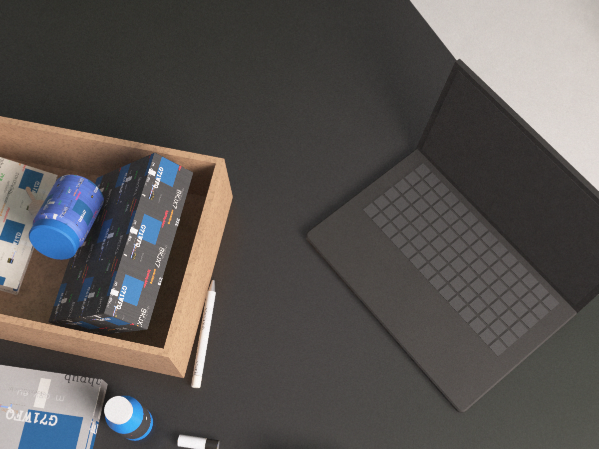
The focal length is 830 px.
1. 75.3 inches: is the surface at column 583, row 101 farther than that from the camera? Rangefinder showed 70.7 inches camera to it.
No.
